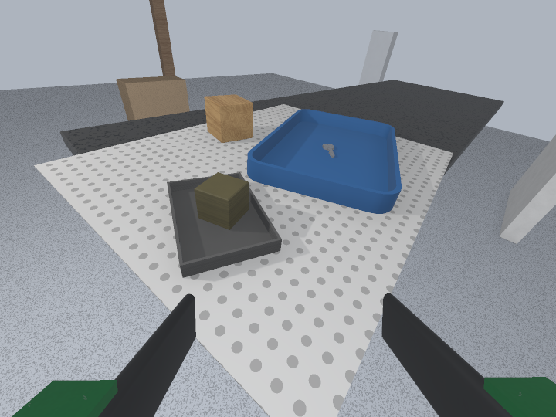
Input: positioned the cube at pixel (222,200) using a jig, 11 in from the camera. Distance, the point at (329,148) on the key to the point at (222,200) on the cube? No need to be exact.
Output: 13 in
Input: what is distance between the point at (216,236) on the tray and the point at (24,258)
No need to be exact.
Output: 69 in
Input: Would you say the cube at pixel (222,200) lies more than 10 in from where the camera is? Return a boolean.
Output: True
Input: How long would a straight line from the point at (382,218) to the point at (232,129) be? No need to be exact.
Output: 14 in
